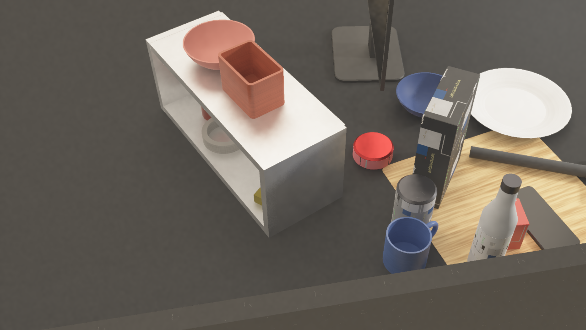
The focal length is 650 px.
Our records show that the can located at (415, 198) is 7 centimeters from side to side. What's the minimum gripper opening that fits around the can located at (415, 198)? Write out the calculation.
True span ≈ 7.0 cm (given)
There's nothing to calculate: the width is 7.0 cm.
